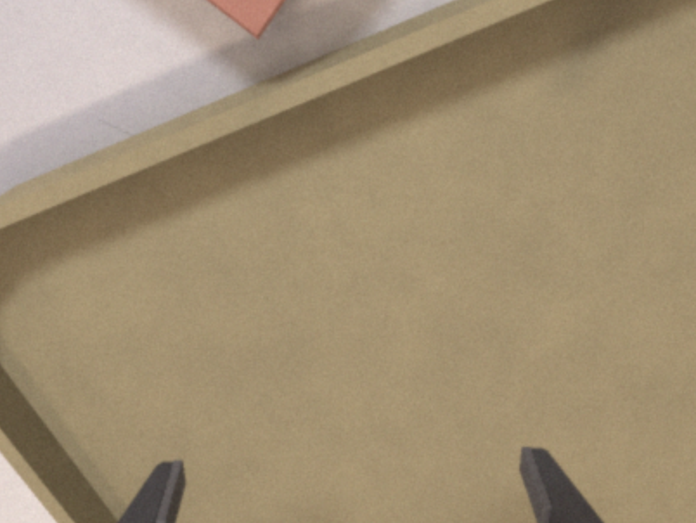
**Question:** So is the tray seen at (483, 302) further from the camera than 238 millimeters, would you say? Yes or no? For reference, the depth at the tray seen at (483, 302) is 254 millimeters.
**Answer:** Yes.

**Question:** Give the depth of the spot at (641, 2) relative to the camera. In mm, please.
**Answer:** About 215 millimeters.

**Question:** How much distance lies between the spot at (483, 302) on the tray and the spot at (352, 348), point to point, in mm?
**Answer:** About 48 millimeters.

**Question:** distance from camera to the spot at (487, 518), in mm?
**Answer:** About 295 millimeters.

